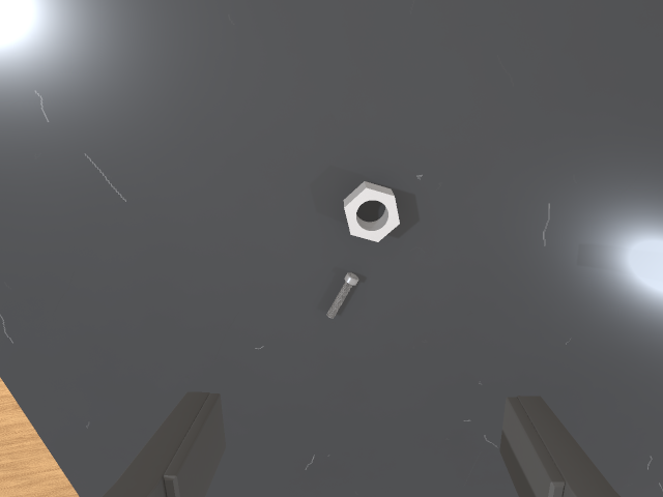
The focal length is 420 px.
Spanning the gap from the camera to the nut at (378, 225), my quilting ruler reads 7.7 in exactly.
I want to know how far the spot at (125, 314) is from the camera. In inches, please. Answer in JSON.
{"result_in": 8.8}

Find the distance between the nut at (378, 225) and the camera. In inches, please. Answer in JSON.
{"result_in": 7.7}

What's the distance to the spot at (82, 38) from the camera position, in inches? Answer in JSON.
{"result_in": 6.8}

